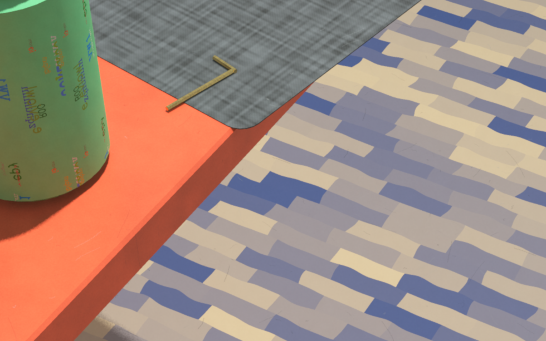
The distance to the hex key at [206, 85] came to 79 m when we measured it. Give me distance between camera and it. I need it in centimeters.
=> Roughly 78.8 cm. The 79 m figure must have the wrong number or unit.
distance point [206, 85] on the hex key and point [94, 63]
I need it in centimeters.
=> 10.2 cm
